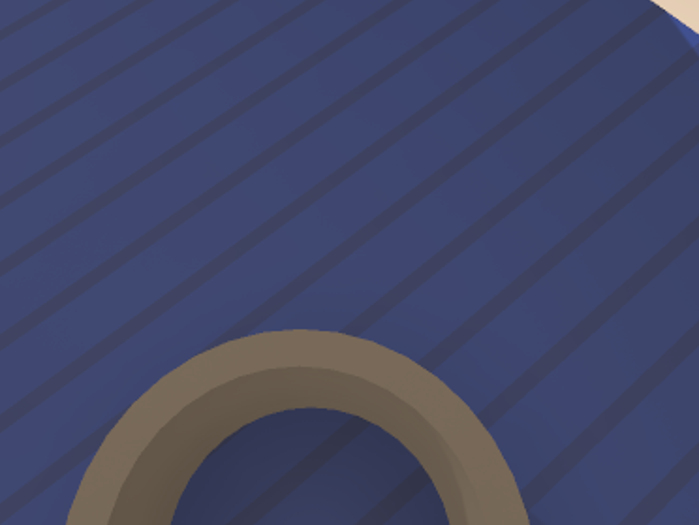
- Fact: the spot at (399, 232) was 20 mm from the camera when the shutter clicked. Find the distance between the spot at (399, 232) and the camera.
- I think there's been a mix-up: it looks like 20.5 cm, not 20 mm.
